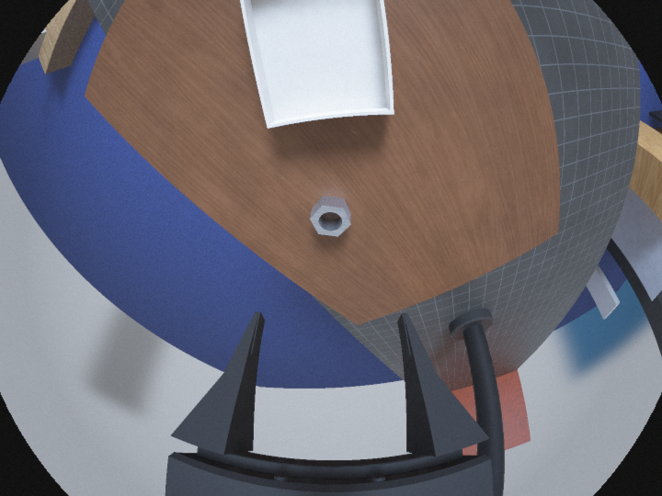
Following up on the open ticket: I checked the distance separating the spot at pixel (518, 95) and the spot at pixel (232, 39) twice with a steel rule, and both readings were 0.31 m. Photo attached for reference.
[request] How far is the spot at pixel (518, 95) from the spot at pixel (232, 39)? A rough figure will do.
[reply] 0.31 m
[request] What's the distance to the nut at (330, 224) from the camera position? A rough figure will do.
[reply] 0.28 m
